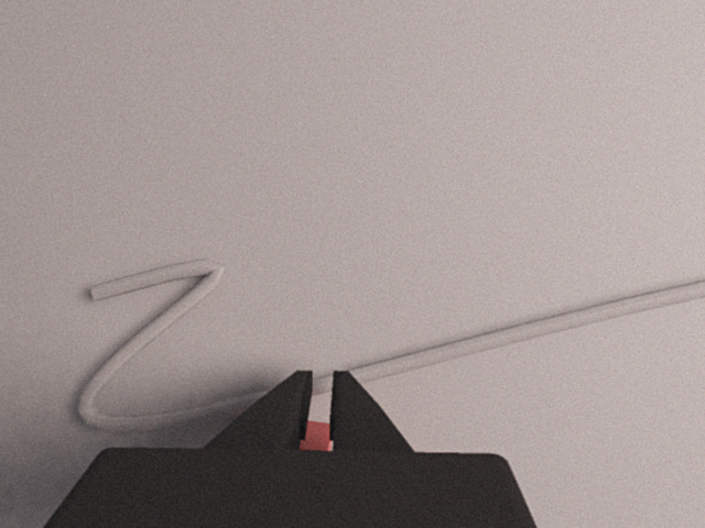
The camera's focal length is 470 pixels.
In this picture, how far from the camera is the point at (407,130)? 195 mm
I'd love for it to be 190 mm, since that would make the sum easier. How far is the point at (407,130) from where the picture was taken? 195 mm
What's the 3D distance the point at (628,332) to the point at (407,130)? 123 mm
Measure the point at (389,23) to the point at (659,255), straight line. 146 mm
